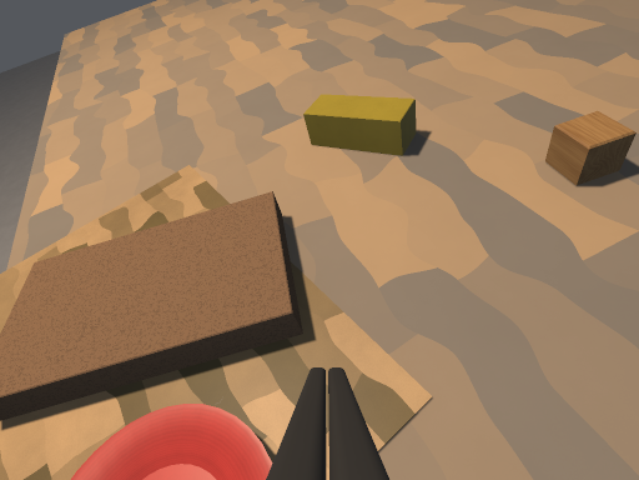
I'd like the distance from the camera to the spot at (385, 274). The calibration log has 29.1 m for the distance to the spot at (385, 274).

I think there's been a mix-up: it looks like 29.1 cm, not 29.1 m.

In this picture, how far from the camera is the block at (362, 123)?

37.9 cm

